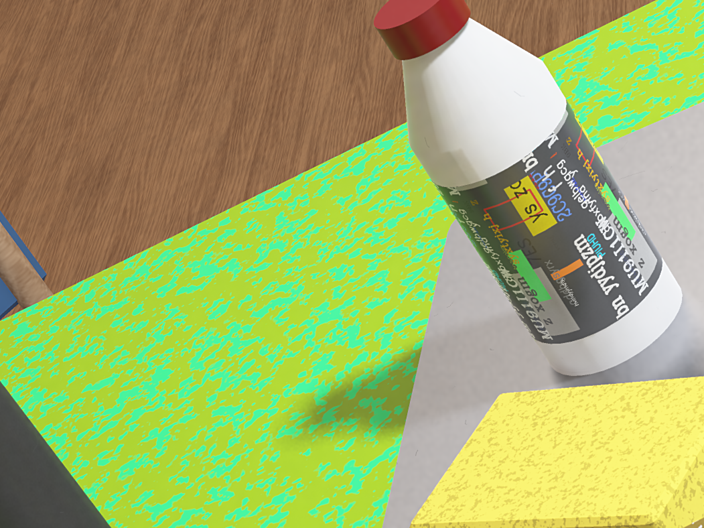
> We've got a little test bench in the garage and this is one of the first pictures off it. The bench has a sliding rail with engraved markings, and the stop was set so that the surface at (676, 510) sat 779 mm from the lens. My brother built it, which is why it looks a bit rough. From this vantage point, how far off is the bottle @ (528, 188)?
886 mm
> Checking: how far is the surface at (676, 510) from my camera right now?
779 mm
